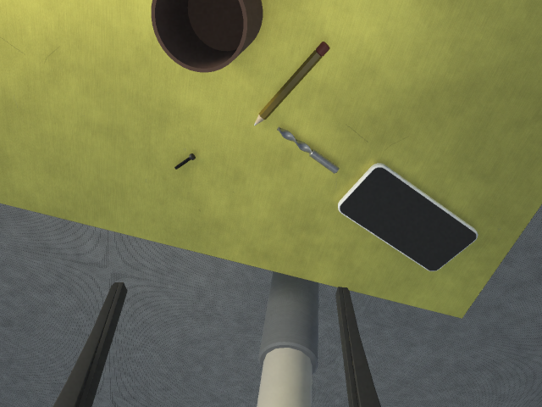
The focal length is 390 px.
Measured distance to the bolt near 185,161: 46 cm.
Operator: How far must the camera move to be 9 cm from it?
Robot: It works out to 37 cm.
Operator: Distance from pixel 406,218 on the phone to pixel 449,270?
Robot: Straight line: 10.8 cm.
